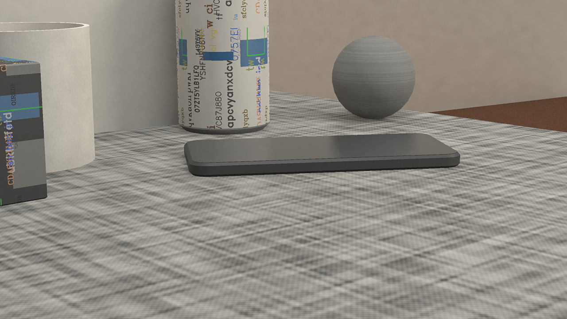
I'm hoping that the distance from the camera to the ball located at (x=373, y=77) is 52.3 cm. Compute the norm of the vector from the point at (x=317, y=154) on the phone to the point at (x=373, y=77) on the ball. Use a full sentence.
Between the point at (x=317, y=154) on the phone and the point at (x=373, y=77) on the ball, the distance is 16.2 cm.

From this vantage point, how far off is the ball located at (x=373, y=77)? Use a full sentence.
Relative to the camera, the ball located at (x=373, y=77) sits at a depth of 72.3 cm.

